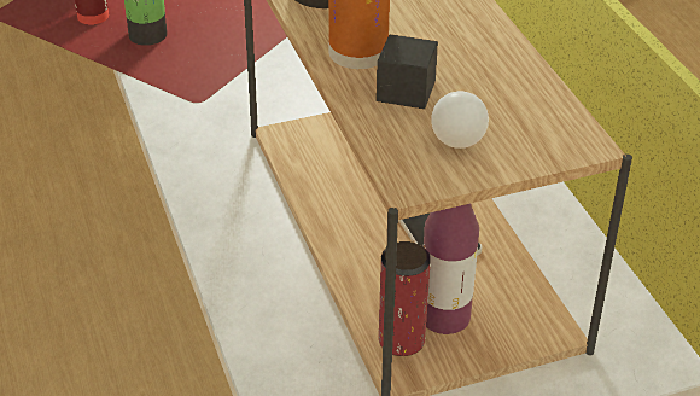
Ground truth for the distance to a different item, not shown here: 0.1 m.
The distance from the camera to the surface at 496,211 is 1.6 m.
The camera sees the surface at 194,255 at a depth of 1.5 m.
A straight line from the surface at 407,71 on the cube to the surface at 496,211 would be 0.4 m long.
